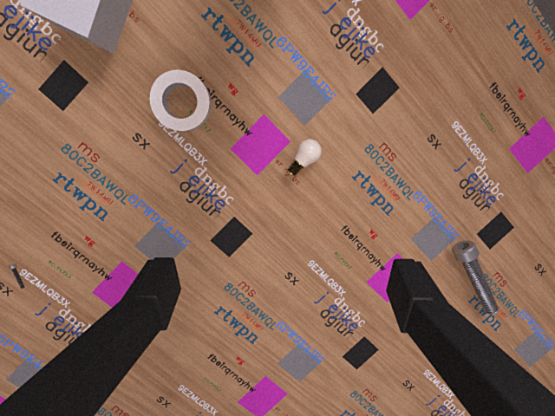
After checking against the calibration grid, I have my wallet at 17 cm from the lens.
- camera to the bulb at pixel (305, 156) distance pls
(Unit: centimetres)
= 31.7
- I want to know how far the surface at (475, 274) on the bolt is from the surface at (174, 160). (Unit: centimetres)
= 35.3
